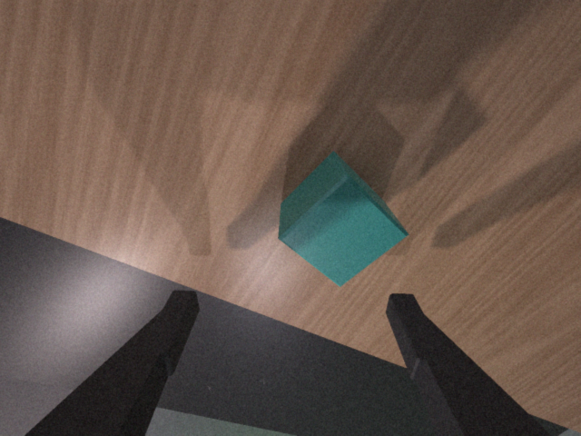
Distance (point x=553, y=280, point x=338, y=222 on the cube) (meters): 0.11
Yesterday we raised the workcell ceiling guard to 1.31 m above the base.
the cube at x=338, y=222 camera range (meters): 0.073
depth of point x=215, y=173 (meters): 0.094
